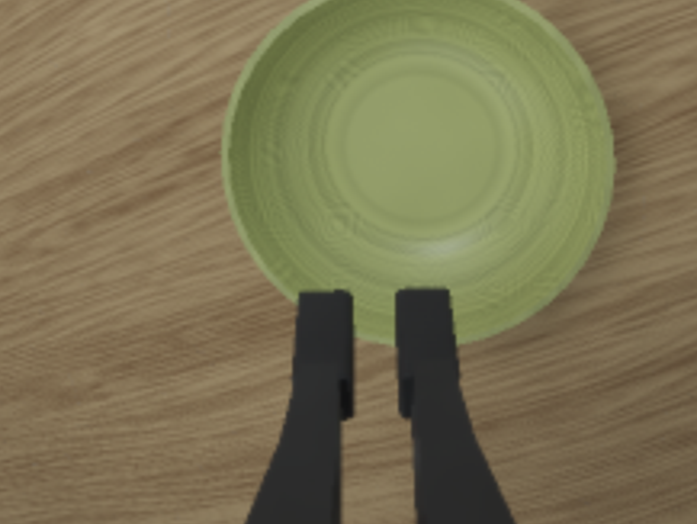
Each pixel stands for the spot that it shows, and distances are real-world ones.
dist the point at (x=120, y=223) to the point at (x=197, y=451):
5.5in.
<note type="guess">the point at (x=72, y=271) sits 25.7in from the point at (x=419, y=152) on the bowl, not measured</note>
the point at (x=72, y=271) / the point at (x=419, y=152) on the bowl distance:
7.4in.
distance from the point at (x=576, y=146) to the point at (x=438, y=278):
3.1in.
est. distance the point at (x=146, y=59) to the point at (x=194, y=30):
1in.
